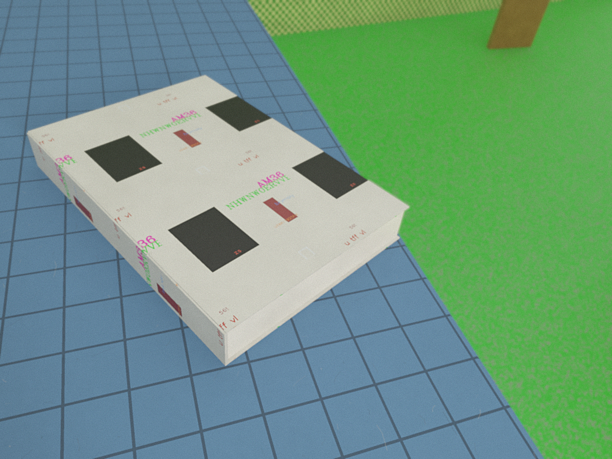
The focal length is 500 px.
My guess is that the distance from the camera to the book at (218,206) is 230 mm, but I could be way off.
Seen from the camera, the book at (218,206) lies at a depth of 324 mm.
